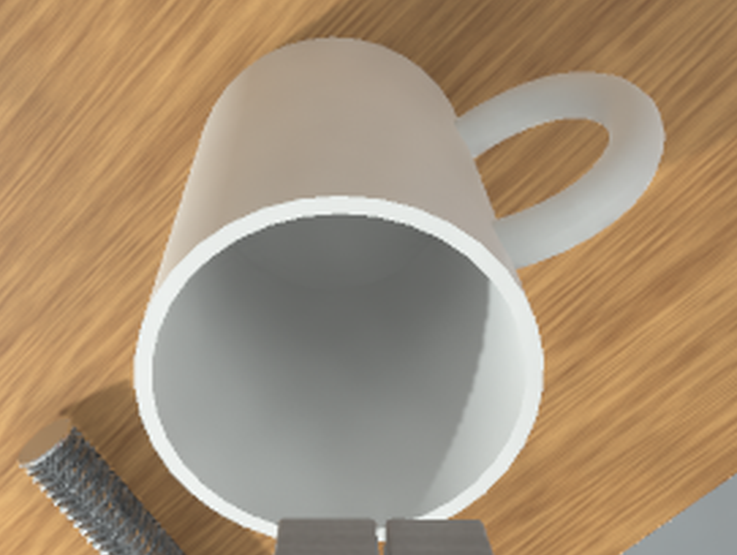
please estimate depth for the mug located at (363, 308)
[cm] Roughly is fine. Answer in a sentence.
It's about 28 centimetres away.
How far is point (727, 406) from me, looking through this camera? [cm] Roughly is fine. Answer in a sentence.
I'd estimate 32 centimetres.
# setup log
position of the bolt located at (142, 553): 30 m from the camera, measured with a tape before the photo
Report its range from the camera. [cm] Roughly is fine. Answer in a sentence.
I think there's been a mix-up: it looks like 30 centimetres, not 30 m.
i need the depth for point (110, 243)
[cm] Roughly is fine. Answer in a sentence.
It's about 28 centimetres away.
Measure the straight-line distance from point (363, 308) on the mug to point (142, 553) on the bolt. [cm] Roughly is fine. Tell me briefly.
roughly 10 centimetres
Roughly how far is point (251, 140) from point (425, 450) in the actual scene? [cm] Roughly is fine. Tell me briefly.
roughly 7 centimetres
